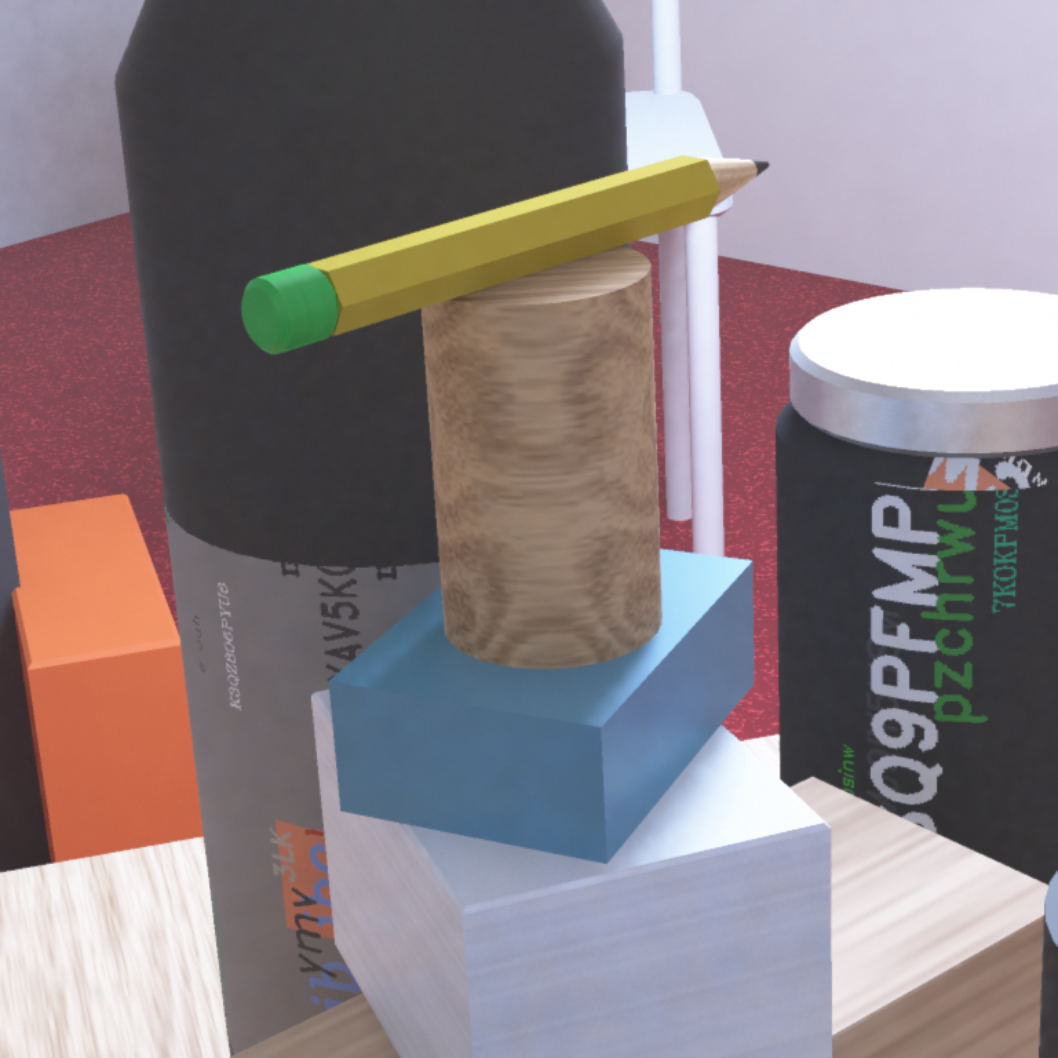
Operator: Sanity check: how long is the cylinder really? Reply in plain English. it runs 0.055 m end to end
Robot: Along its longest axis, the cylinder measures 0.055 m.
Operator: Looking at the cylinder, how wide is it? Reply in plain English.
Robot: The width of the cylinder is 0.031 m.
